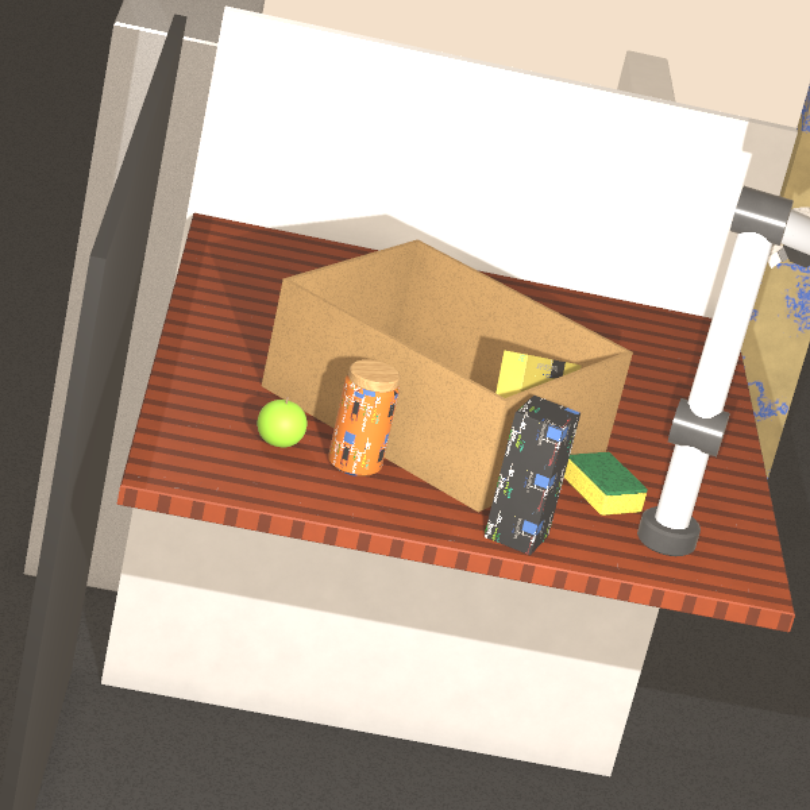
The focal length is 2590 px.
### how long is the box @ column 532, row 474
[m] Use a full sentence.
Along its longest axis, the box @ column 532, row 474 measures 0.2 meters.

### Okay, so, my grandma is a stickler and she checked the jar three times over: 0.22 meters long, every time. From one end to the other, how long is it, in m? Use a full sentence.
The overall length of the jar works out to 0.22 meters.

